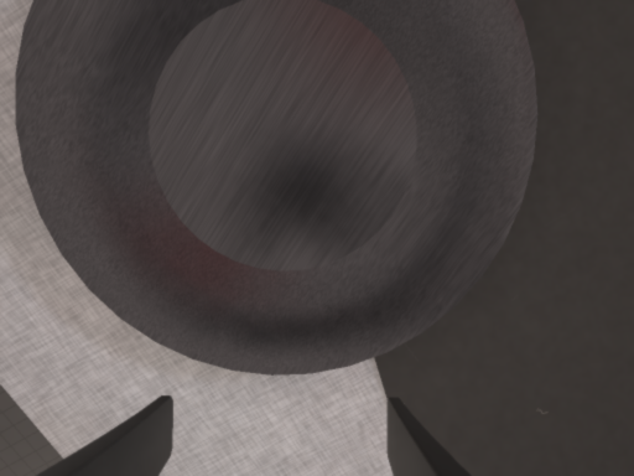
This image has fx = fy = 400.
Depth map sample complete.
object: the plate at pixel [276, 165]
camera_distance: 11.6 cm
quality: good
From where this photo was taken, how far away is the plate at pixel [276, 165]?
11.6 cm
